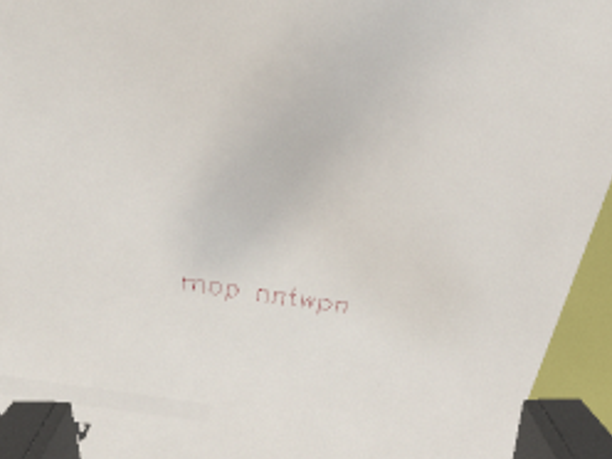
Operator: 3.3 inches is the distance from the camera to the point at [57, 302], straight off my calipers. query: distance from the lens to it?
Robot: 3.3 inches
